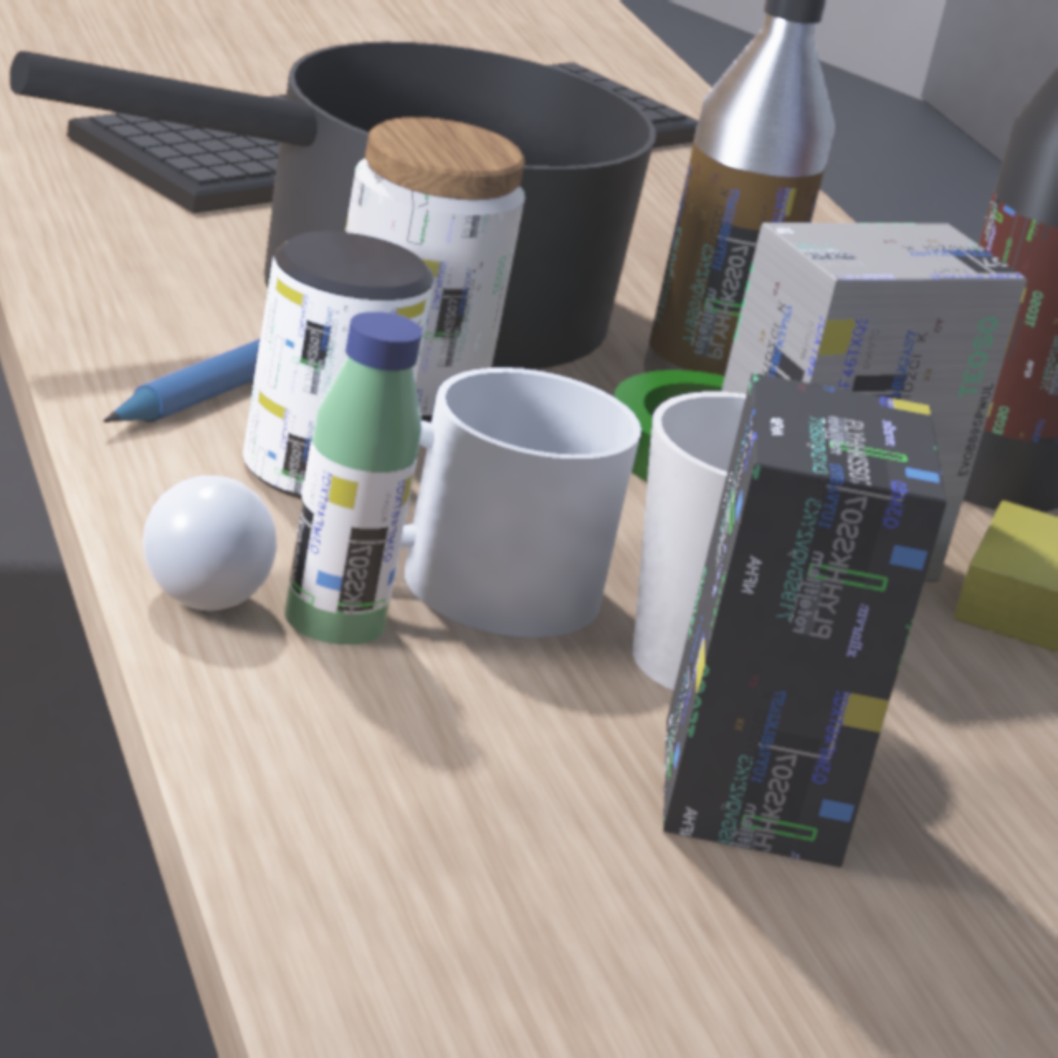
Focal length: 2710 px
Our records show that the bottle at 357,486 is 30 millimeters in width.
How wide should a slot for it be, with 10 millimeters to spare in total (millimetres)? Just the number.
40

